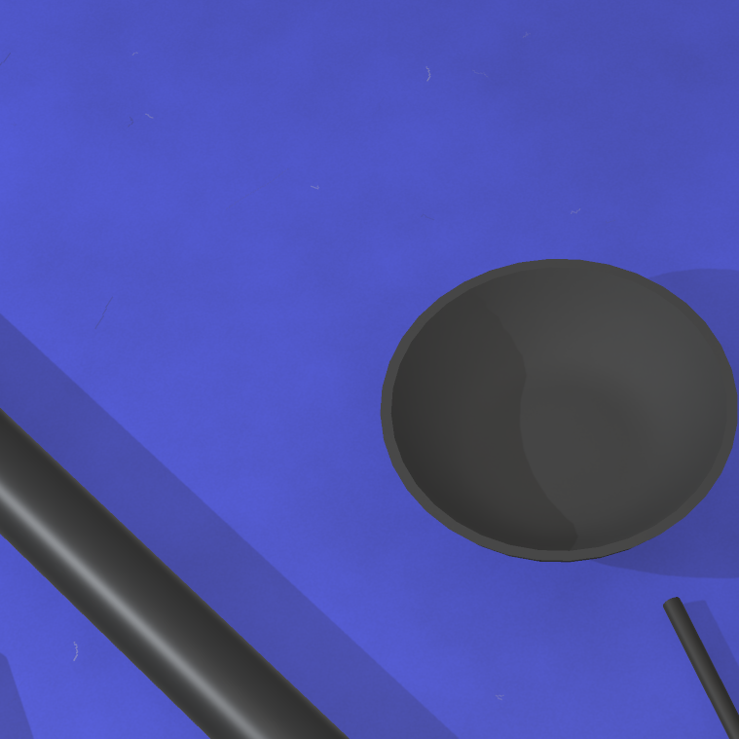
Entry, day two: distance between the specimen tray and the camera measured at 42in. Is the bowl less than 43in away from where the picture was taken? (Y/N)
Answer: Y
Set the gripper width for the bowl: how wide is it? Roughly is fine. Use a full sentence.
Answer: Edge to edge, the bowl spans 4in.
